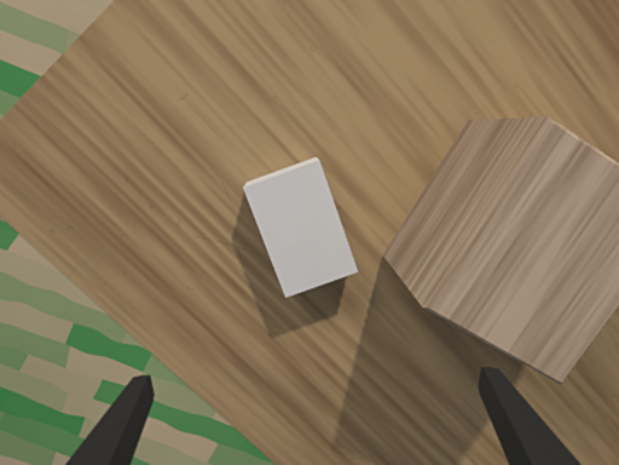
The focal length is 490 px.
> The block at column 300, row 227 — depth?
About 202 mm.
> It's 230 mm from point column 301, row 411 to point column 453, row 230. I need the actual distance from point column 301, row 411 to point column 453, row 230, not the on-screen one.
230 mm.
